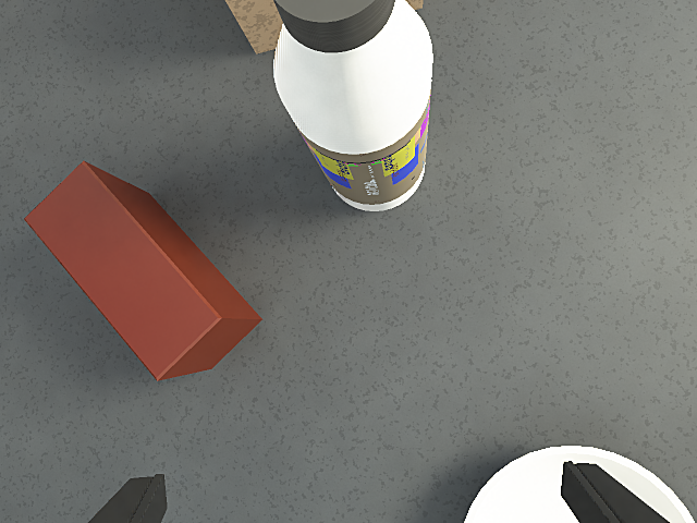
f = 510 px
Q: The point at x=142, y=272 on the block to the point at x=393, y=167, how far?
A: 11 cm
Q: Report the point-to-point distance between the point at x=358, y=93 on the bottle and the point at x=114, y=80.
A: 20.4 cm
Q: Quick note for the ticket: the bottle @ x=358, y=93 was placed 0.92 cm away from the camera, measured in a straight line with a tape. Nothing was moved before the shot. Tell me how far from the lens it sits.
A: Roughly 14.1 cm. The 0.92 cm figure must have the wrong number or unit.
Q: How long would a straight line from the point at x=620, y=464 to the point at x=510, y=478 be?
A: 4.5 cm
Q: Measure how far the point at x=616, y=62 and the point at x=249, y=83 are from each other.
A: 18.8 cm
